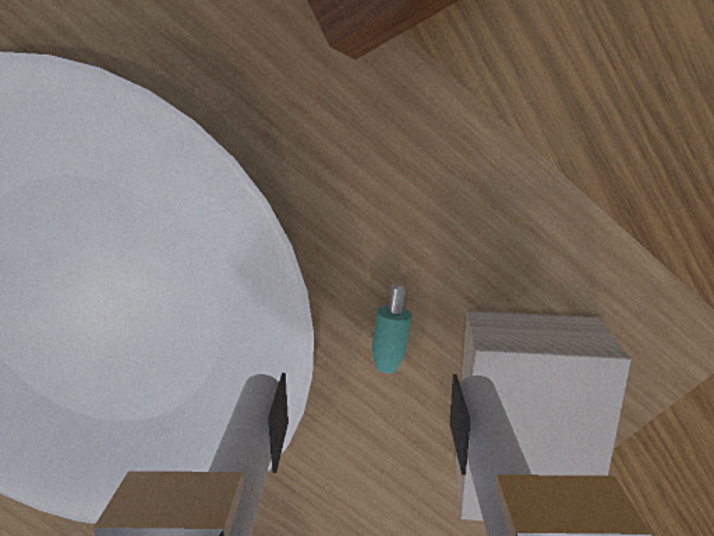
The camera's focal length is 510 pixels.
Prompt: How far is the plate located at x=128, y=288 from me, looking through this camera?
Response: 19.4 cm.

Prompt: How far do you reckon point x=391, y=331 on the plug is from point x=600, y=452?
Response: 7.7 cm.

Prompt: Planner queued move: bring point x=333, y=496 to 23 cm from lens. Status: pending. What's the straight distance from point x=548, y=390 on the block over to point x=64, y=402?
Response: 19.4 cm.

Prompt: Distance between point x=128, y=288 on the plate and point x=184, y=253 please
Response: 2.8 cm.

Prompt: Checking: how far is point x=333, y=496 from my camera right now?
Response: 22 cm.

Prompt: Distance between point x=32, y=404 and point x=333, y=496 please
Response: 13.4 cm.

